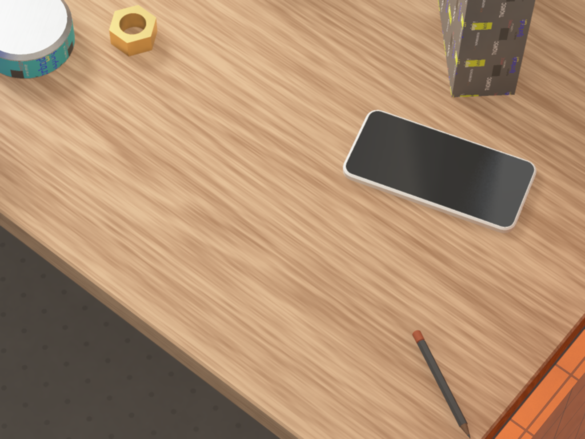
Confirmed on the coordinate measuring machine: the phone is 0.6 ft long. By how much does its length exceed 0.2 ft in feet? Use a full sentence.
That comes to 0.4 ft.
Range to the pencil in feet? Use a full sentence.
The camera is separated from the pencil by 5 ft.
